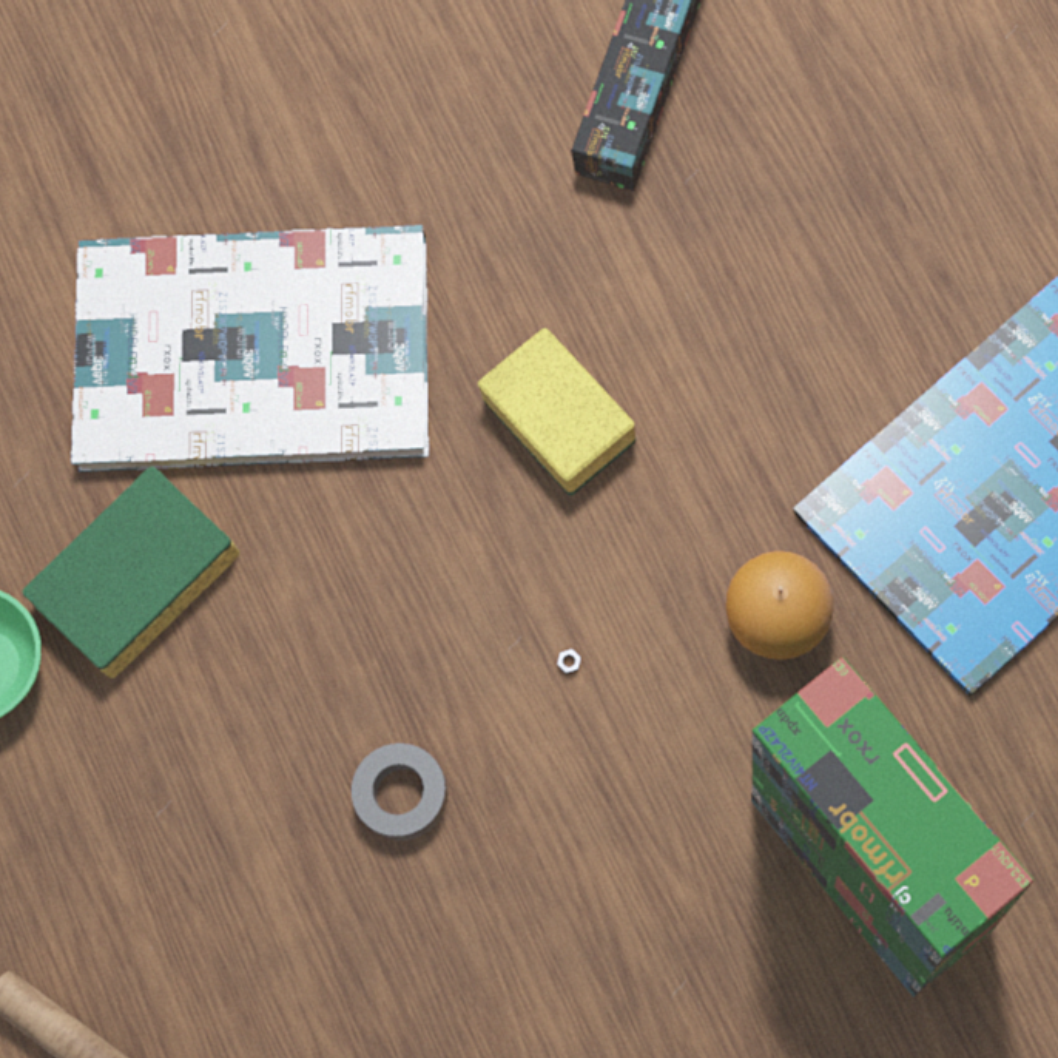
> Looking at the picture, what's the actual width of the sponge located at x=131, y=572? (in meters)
0.08 meters.
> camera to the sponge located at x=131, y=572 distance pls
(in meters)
1.47 meters.
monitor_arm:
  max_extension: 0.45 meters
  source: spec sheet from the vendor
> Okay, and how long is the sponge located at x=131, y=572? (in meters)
0.11 meters.
